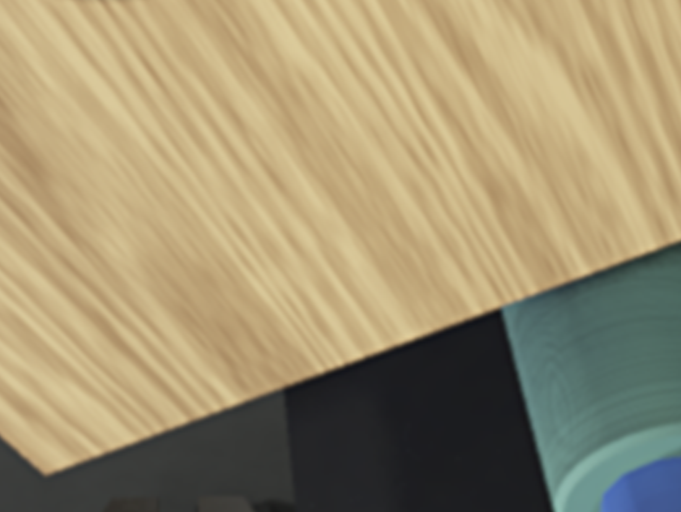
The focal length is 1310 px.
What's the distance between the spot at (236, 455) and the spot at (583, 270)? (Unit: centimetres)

approx. 128.2cm

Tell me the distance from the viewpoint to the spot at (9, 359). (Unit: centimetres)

approx. 46.6cm

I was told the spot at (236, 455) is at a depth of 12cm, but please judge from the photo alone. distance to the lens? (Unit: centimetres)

approx. 170.2cm

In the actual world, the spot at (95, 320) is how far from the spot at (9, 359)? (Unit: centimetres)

approx. 3.8cm

